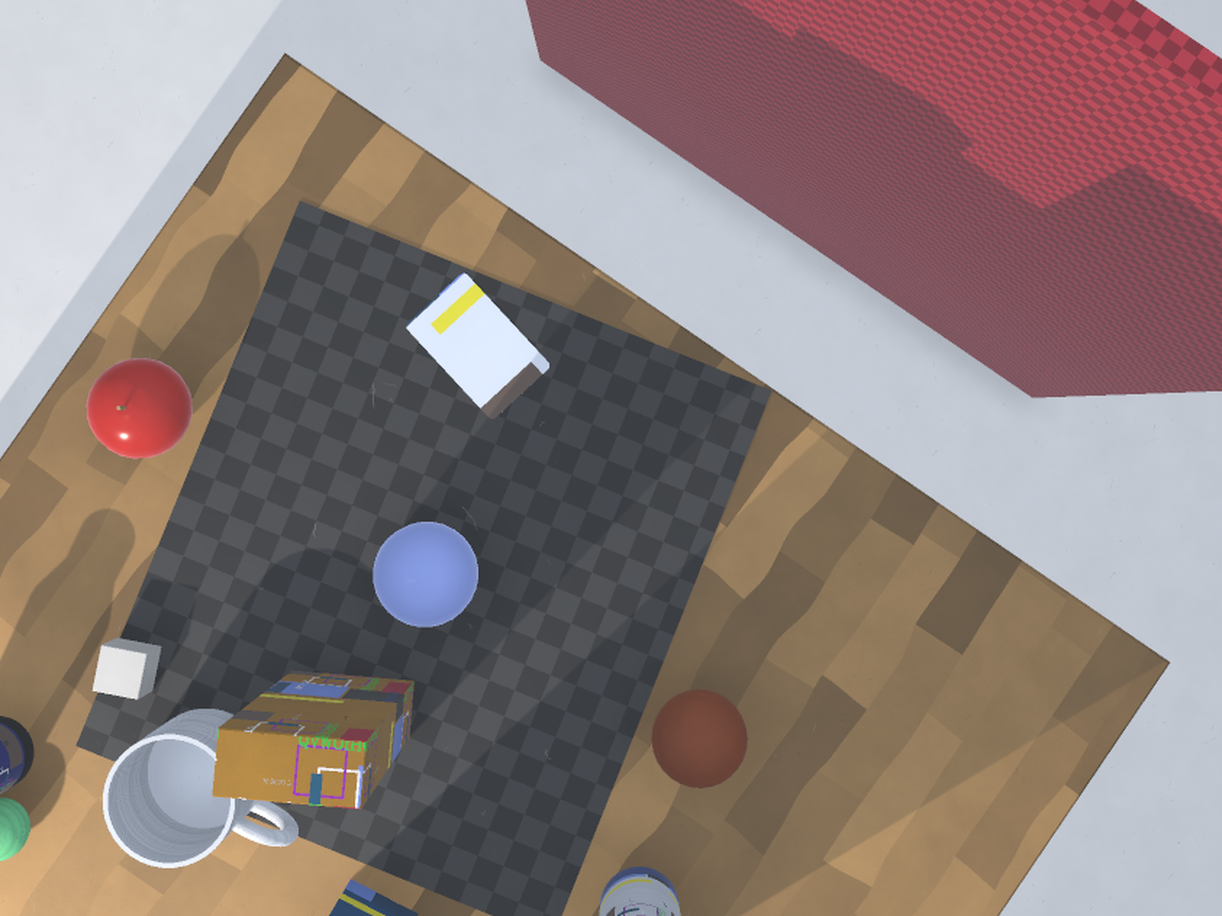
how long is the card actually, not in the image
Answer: 8.5 cm
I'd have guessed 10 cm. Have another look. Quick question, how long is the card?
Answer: 8.5 cm
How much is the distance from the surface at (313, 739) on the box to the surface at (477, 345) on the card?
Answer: 29.1 cm
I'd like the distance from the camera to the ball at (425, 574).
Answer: 89.7 cm
